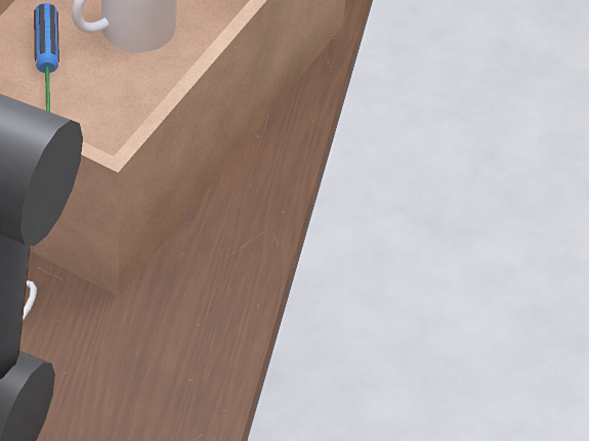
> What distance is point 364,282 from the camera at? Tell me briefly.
3 meters, roughly.
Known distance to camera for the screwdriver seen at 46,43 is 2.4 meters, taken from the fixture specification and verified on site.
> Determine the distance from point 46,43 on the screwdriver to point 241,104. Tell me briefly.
I get 0.2 meters.
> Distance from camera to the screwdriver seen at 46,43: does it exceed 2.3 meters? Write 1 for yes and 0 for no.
1
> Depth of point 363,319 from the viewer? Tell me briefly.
Depth: 3.1 meters.
